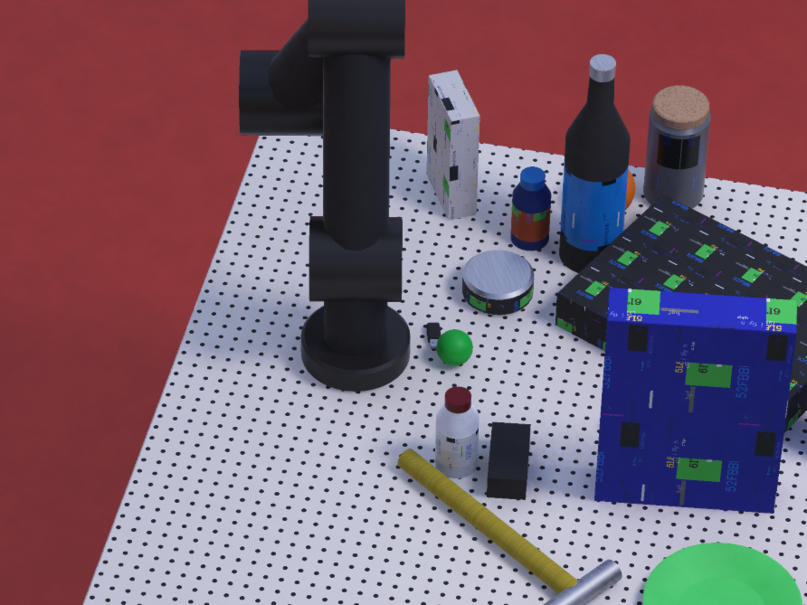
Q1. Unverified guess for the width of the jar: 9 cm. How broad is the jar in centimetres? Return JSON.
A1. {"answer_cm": 7}

